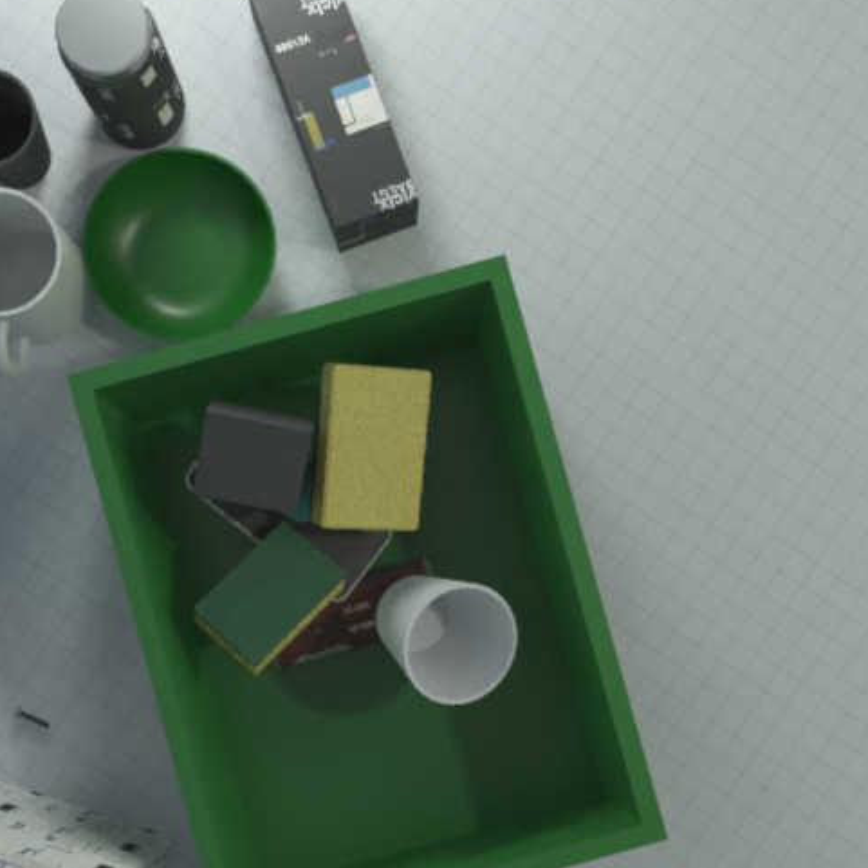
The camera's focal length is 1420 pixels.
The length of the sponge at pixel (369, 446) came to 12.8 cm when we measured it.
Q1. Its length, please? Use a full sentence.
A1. The overall length of the sponge at pixel (369, 446) works out to 12.8 cm.

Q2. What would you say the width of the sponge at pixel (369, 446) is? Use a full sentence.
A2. Edge to edge, the sponge at pixel (369, 446) spans 8.9 cm.

